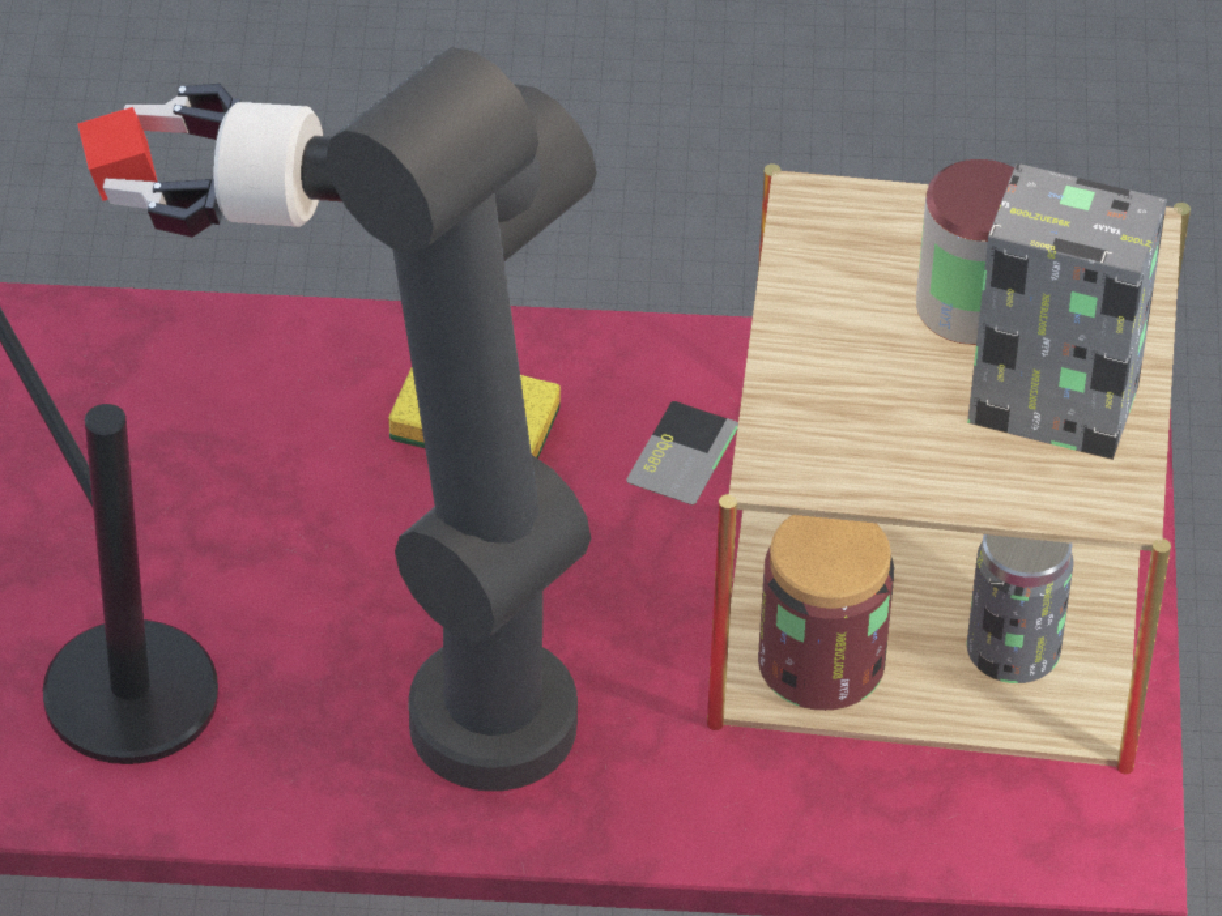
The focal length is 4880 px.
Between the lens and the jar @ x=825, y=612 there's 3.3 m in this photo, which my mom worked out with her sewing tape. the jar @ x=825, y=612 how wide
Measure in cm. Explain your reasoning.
Distance ≈ 330.0 cm (your figure)
Edge pixels: (761, 608), (888, 620)
Size in pixels = √((888 - 761)² + (620 - 608)²) = 128 px
True size = distance · size in pixels / focal length = 330.0 · 128 / 4880 = 8.7 cm
